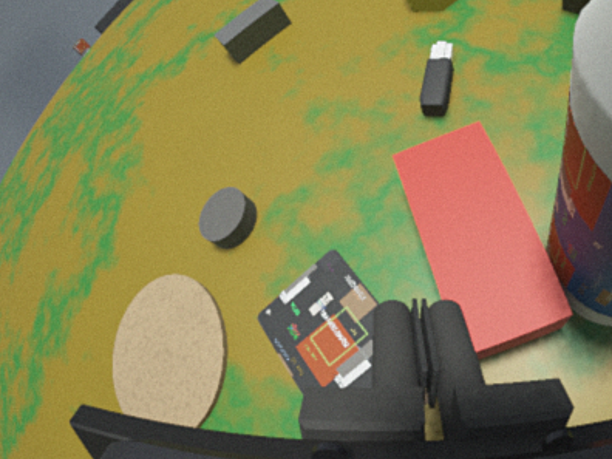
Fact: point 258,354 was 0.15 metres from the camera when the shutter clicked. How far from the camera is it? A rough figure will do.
0.15 metres from the camera.

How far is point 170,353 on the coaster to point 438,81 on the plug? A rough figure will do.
It comes to 0.17 metres.

